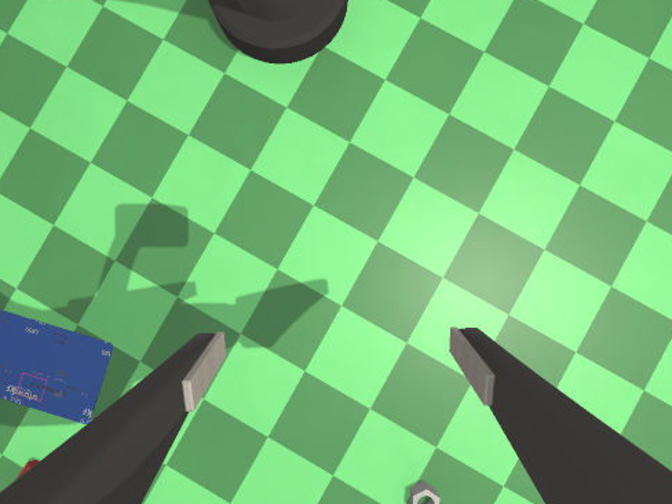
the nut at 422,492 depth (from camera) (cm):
21.6
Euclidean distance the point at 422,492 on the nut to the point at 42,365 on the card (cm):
25.4
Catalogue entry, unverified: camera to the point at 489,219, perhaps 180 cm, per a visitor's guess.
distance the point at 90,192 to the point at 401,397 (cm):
24.4
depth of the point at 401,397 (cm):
22.6
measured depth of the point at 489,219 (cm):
22.8
